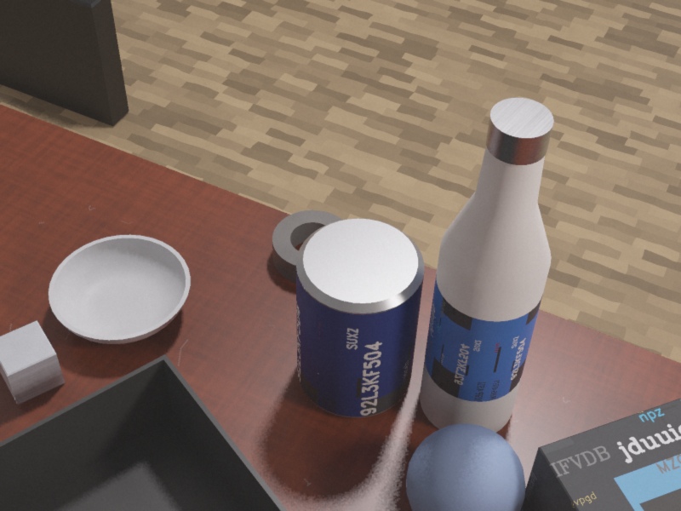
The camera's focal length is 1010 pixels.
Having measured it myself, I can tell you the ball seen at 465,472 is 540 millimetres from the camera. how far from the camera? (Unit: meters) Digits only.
0.54

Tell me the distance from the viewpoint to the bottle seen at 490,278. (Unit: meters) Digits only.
0.526

